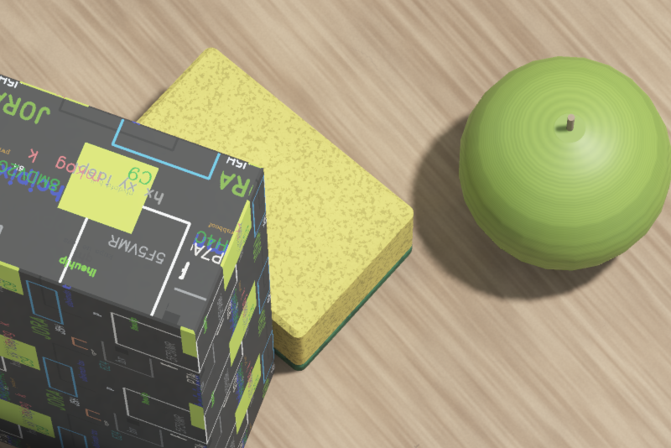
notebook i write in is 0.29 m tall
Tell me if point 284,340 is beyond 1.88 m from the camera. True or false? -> False.
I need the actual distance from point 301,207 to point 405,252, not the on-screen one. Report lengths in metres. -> About 0.05 m.
